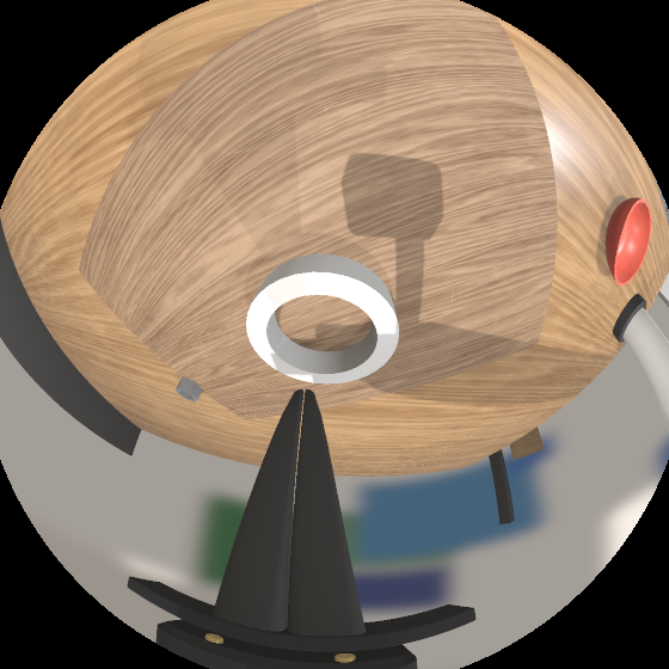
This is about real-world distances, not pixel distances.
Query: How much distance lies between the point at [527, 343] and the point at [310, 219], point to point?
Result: 9.6 inches
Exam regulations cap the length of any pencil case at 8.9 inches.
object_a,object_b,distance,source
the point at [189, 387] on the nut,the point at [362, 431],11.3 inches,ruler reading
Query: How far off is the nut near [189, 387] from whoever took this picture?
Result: 10.3 inches
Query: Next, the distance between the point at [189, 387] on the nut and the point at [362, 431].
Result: 11.3 inches
